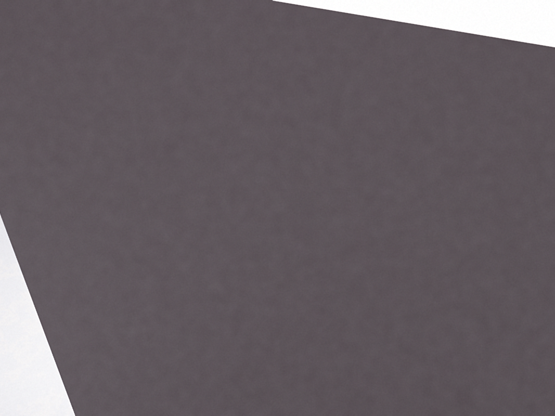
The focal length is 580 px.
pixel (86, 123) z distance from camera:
8.4 in
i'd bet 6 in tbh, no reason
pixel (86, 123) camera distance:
8.4 in
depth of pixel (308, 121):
6.8 in
